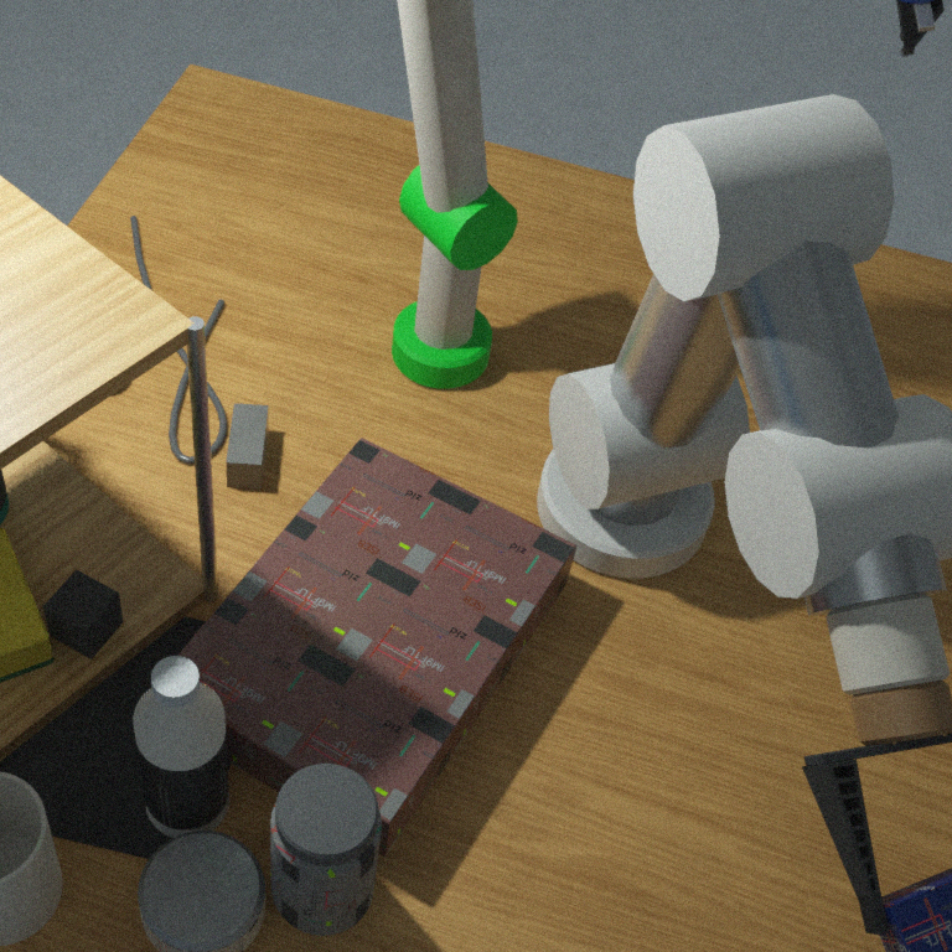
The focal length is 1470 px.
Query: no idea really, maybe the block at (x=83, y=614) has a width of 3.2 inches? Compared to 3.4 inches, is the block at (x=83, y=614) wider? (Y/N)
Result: N
